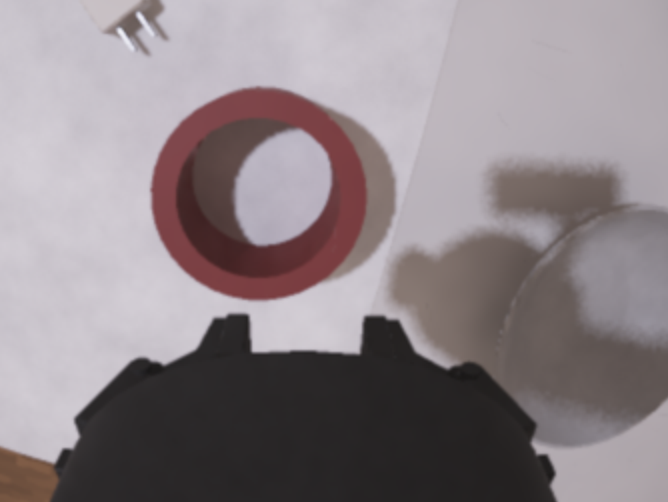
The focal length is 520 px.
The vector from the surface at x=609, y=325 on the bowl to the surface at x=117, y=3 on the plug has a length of 368 mm.
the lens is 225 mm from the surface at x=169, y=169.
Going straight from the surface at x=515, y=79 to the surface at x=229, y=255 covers 186 mm.
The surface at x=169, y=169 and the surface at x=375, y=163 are 113 mm apart.
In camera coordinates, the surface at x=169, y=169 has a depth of 225 mm.
